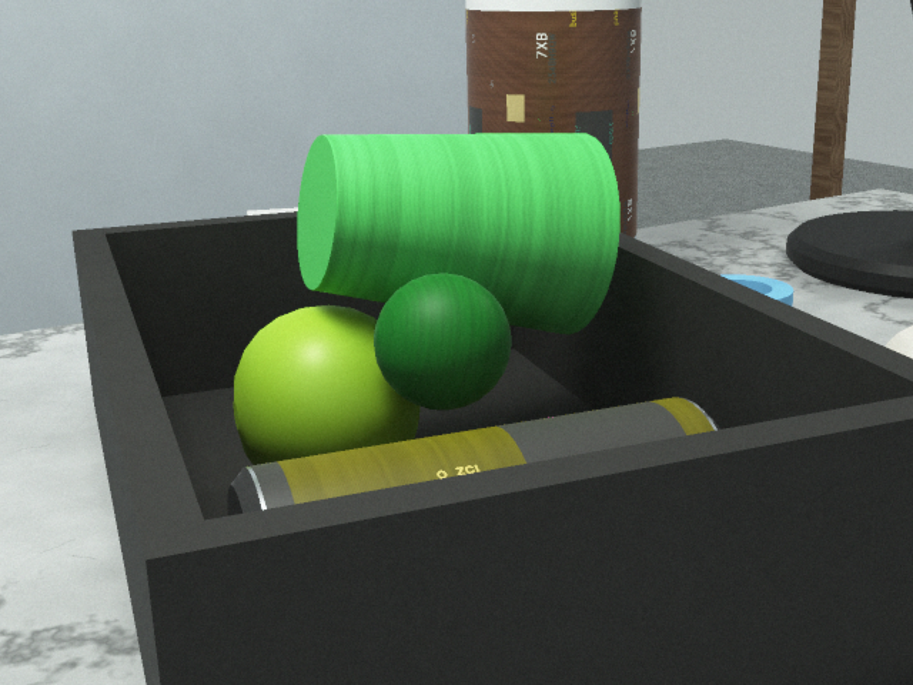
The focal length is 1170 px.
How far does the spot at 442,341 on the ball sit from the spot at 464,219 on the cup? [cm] 4.6
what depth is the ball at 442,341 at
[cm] 34.5
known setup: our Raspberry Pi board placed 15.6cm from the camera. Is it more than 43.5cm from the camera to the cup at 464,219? No.
